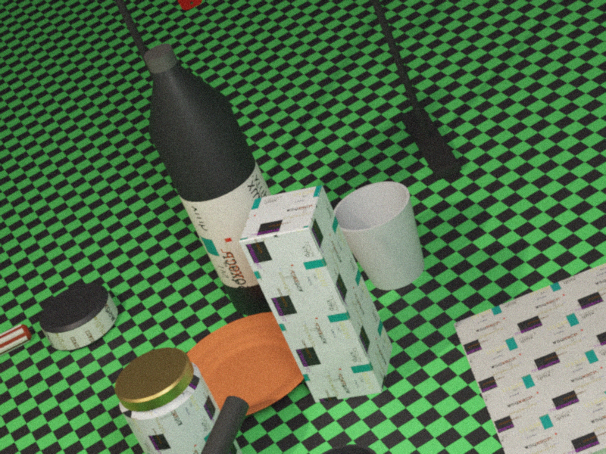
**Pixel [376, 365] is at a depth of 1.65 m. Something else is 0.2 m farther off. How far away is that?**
1.85 m.

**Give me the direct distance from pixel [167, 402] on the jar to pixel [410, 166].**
0.56 m.

